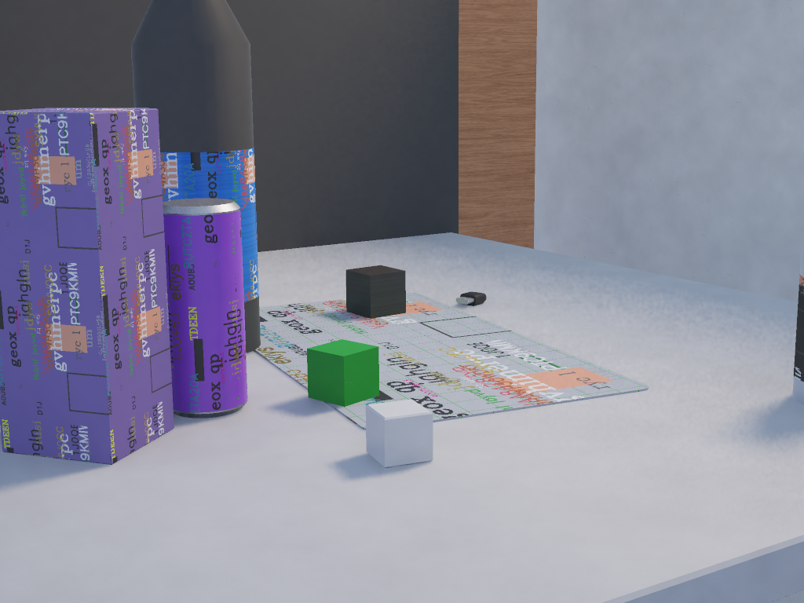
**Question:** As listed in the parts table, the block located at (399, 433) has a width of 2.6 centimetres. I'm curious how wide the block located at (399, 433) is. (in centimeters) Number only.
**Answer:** 2.6

